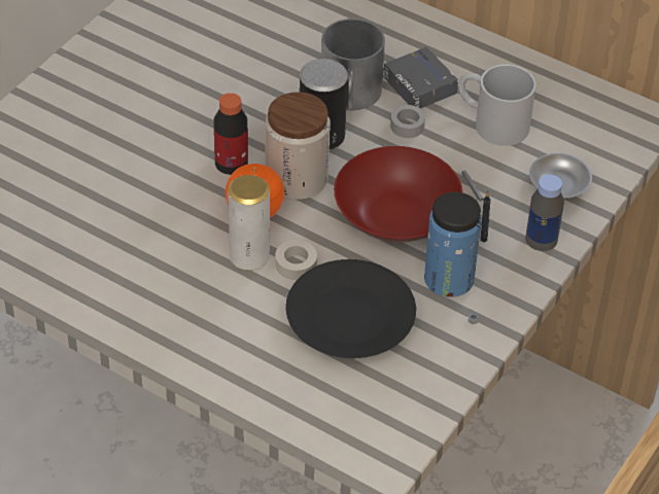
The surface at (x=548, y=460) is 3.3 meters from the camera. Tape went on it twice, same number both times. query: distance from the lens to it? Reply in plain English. It's 3.3 meters, as stated.
